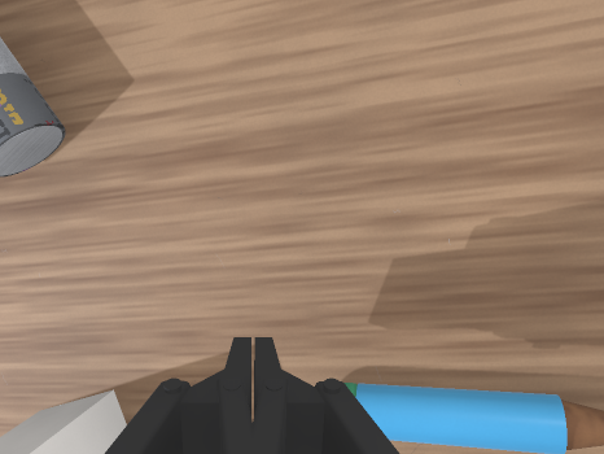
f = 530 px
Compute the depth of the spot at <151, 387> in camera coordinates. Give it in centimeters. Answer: The camera is 21.2 centimeters from the spot at <151, 387>.
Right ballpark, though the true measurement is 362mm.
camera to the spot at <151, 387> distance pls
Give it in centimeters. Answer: It's 36.2 centimeters.
